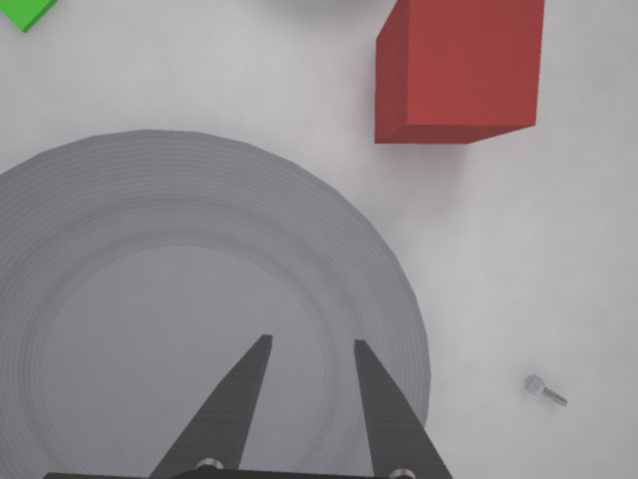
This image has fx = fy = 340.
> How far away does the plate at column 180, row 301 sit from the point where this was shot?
The depth of the plate at column 180, row 301 is 15.7cm.
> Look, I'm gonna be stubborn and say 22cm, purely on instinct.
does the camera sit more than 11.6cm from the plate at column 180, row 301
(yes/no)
Yes.
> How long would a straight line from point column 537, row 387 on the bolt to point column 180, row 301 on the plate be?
Going straight from point column 537, row 387 on the bolt to point column 180, row 301 on the plate covers 18cm.
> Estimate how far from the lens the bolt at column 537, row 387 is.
Measured from the camera, the bolt at column 537, row 387 is 17.2cm away.
